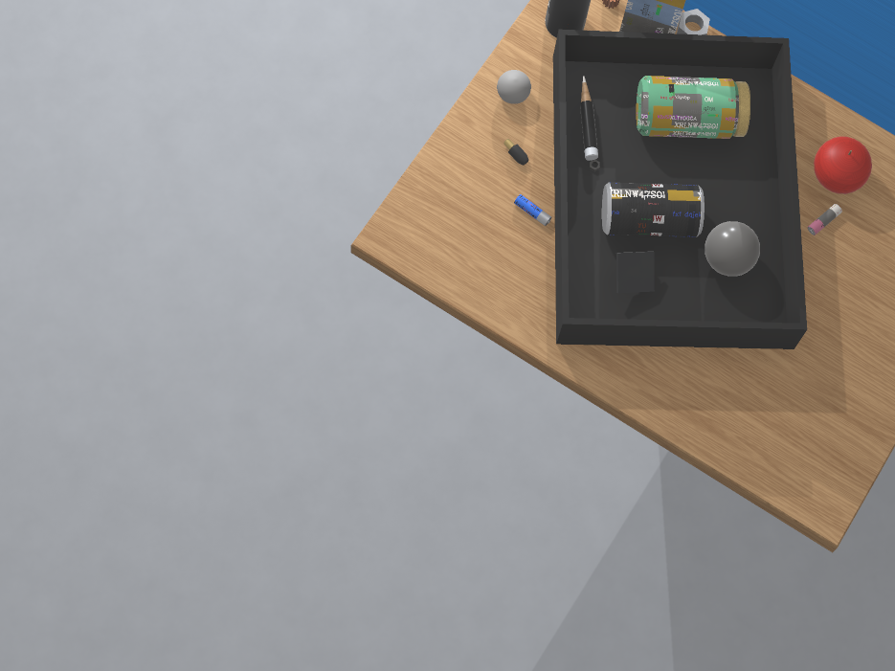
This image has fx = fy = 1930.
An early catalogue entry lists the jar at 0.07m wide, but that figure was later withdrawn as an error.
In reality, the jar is 0.08m wide.
